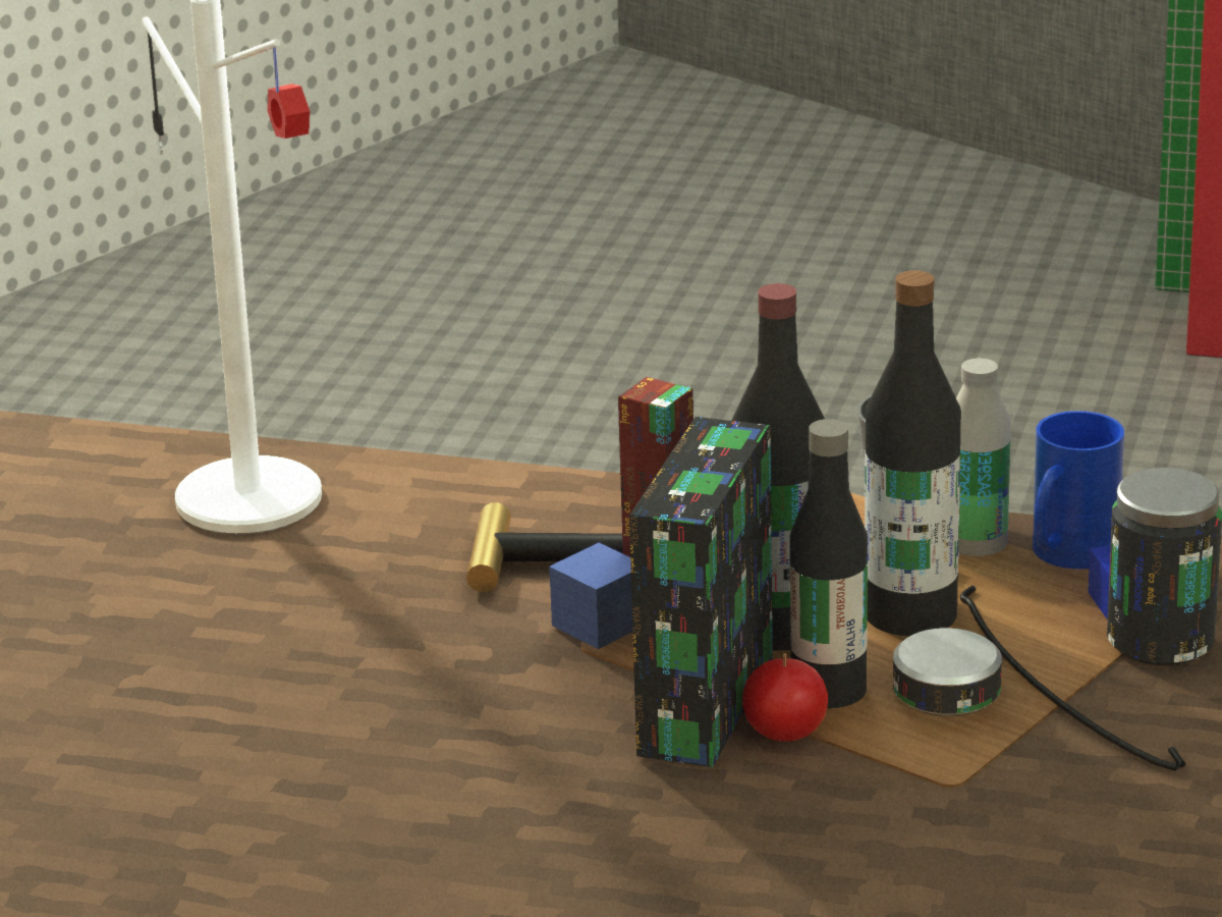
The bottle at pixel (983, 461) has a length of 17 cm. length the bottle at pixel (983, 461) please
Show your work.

Actual span ~ 17.0 cm (as stated)
Answer: 17.0 cm
